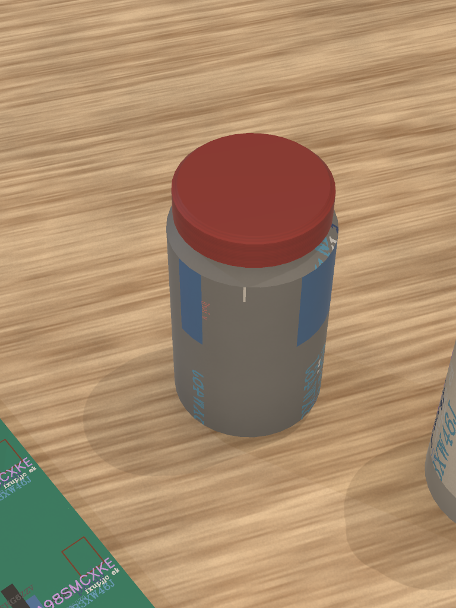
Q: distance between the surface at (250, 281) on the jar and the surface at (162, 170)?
Somewhere around 195 mm.
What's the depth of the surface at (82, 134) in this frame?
It's about 554 mm away.
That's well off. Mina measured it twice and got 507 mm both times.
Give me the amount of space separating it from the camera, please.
The depth is 507 mm.
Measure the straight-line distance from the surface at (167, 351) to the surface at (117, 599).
Straight line: 115 mm.
